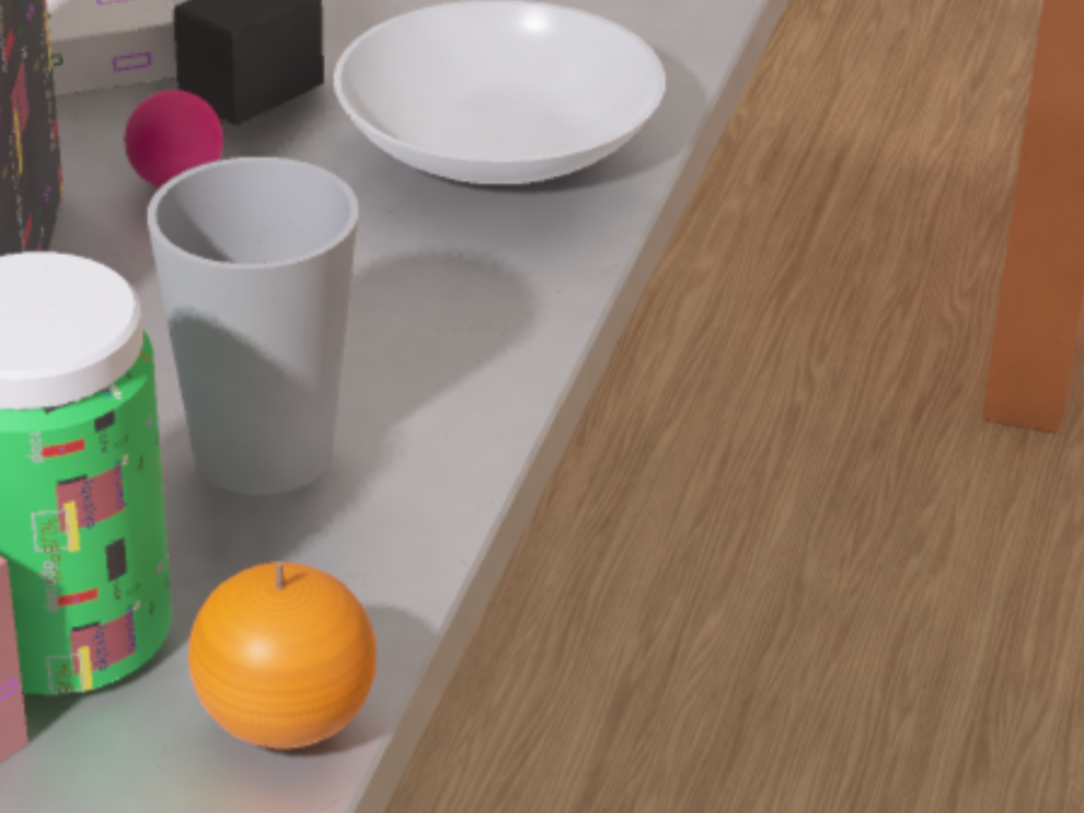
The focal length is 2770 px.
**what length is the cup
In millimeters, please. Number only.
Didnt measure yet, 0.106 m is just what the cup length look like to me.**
123

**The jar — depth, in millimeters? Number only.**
872

